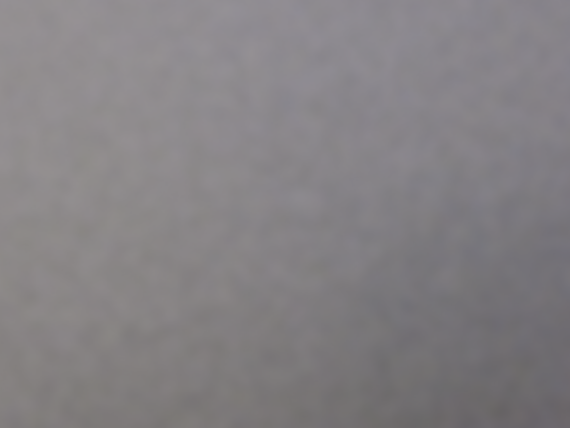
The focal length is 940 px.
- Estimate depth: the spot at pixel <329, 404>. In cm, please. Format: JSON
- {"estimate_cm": 21.9}
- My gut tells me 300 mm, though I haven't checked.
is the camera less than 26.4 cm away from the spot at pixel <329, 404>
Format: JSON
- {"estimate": true}
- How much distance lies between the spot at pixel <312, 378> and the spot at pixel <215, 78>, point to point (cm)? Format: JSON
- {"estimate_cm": 8}
